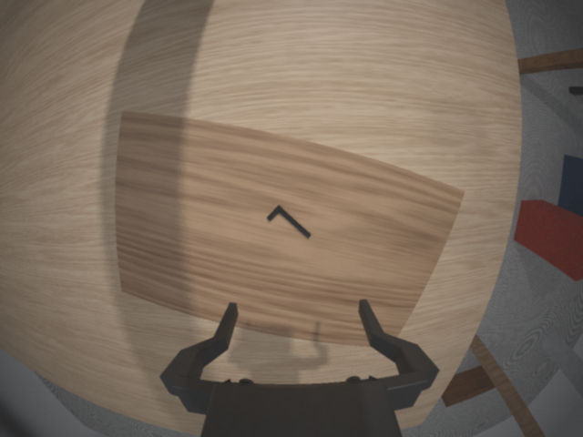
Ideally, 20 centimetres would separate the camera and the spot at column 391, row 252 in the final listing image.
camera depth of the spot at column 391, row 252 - 25 centimetres
